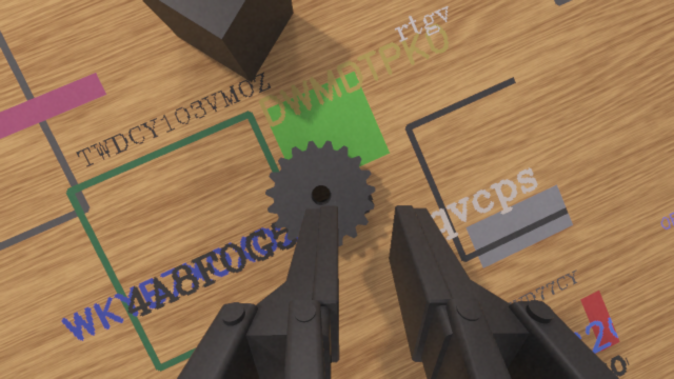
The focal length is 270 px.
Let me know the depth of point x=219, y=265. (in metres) 0.136 meters.
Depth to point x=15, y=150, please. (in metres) 0.129 meters.
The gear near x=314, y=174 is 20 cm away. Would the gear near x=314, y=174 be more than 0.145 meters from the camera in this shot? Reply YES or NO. YES.
